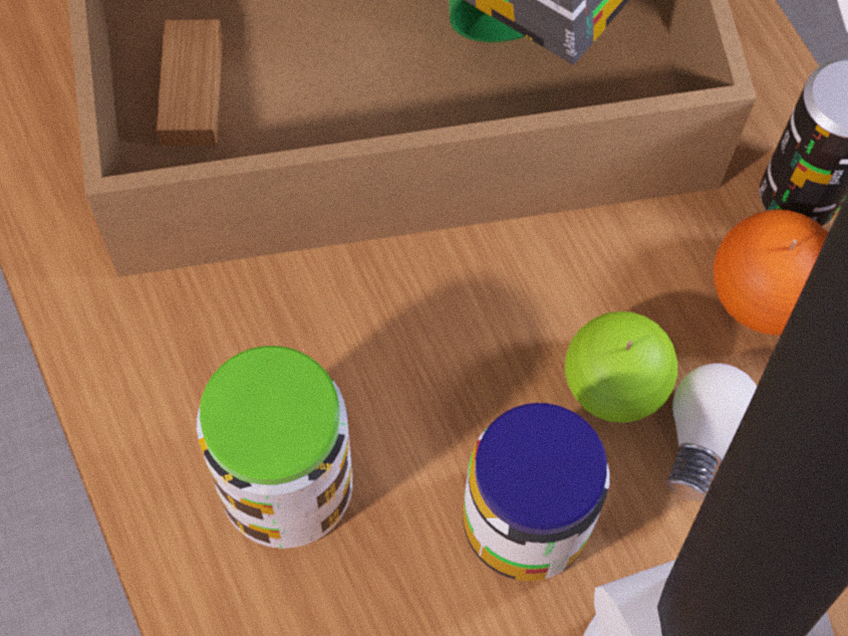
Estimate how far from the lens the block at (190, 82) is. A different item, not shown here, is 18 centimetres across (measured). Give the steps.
Real size ≈ 4.0 cm
Opposite edges: (160, 81), (219, 84)
Size in pixels = √((219 - 160)² + (84 - 81)²) = 59 px
Focal length ≈ 1590 px
Depth = focal length · real size / size in pixels = 1590 · 4.0 / 59 = 107.8 cm
